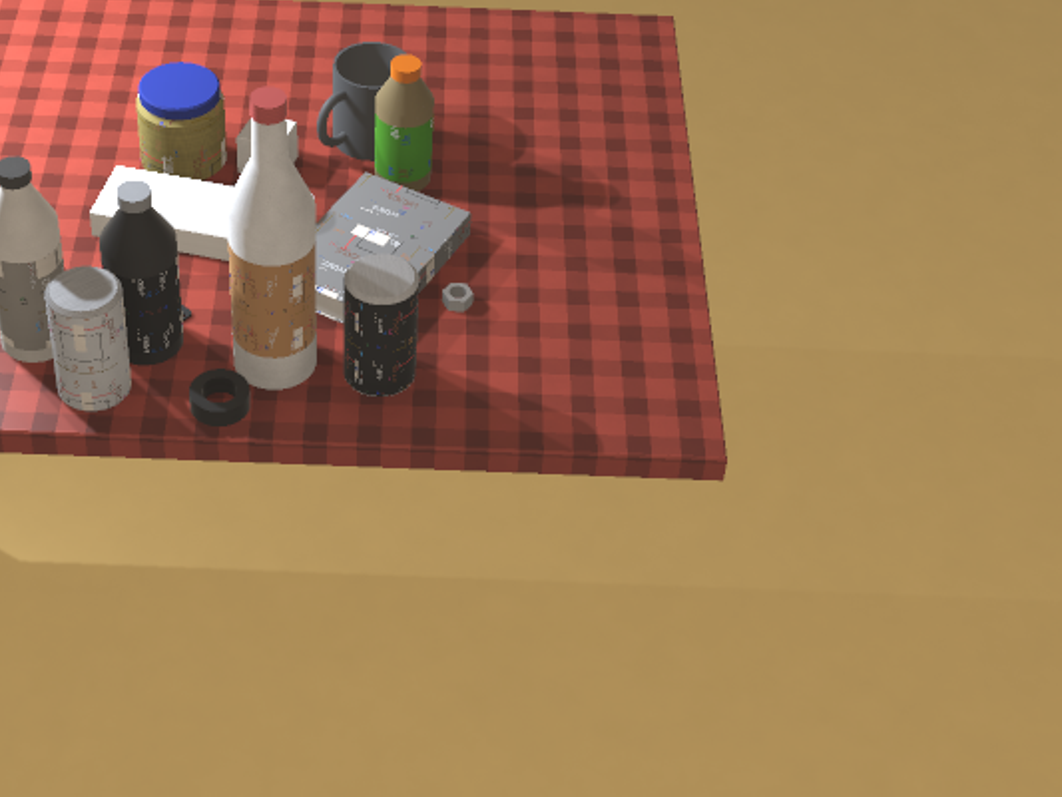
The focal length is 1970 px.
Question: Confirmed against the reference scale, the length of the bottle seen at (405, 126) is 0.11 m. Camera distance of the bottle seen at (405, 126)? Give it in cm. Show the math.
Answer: Physical span = 11.0 cm, as given
Opposite edges: (404, 54), (404, 186)
Span in pixels = 186 − 54 = 132 px
Distance = focal length × physical span ÷ span in pixels = 1970 × 11.0 ÷ 132 = 164.2 cm
